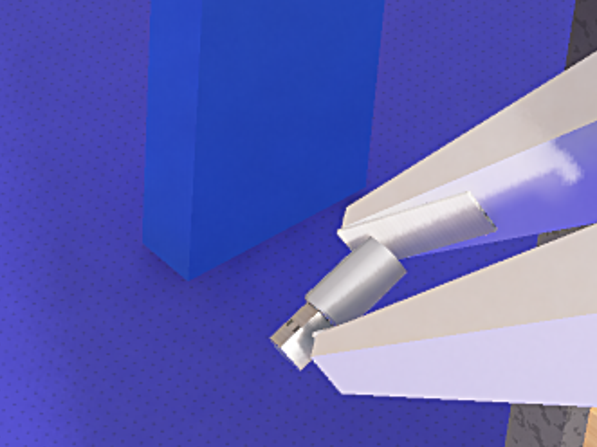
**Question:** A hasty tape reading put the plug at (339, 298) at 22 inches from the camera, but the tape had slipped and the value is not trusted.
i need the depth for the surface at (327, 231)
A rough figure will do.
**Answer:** Approximately 83 inches.

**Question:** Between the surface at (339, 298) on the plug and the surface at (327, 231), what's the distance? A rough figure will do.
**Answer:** Approximately 58 inches.

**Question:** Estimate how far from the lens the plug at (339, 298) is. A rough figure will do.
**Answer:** Approximately 25 inches.

